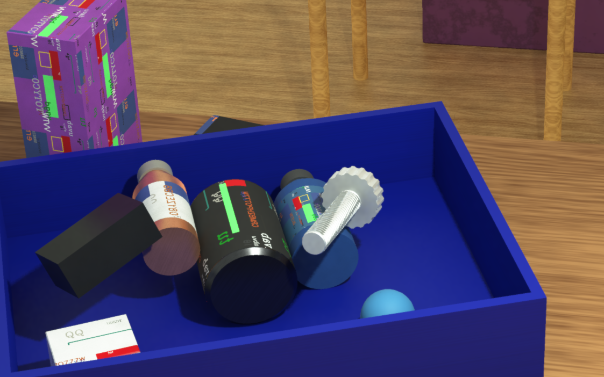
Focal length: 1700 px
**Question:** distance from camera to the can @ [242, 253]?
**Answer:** 1.31 metres

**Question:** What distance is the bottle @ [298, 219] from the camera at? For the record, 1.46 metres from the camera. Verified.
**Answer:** 1.46 metres

